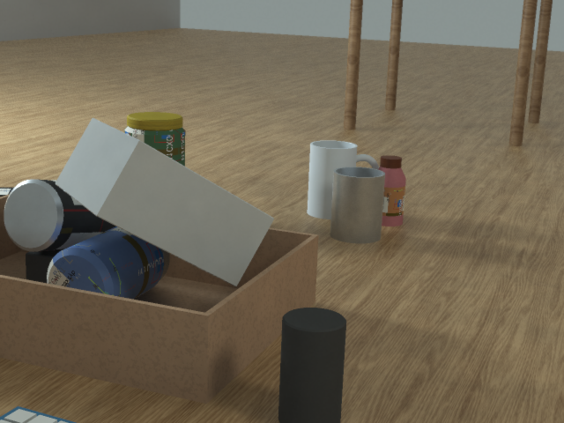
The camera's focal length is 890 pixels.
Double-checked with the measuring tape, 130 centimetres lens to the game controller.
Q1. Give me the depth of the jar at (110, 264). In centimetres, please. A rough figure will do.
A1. 84 centimetres

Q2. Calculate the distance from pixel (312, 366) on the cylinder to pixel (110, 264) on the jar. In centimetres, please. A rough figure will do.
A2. 27 centimetres

